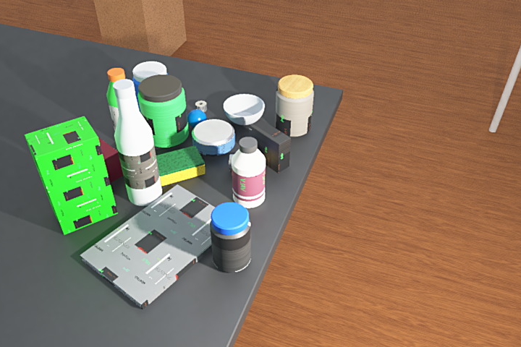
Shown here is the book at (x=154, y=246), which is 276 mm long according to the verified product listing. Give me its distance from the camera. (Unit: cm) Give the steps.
True size = 27.6 cm (your figure)
Endpoints: (110, 283), (203, 201)
Size in the image = sqrt((203 - 110)^2 + (283 - 201)^2) = 124 px
Focal length ≈ 500 px
Depth = focal length * true size / size in the image = 500 * 27.6 / 124 = 111.3 cm
